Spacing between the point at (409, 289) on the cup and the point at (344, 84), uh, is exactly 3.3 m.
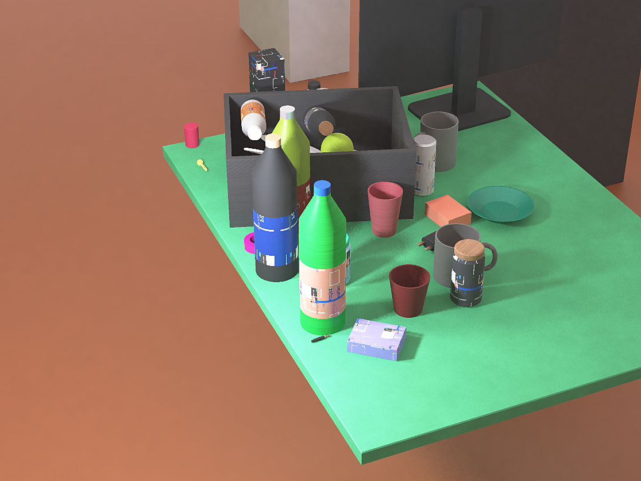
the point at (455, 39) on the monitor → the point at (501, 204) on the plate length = 0.61 m
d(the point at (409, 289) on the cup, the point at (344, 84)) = 3.3 m
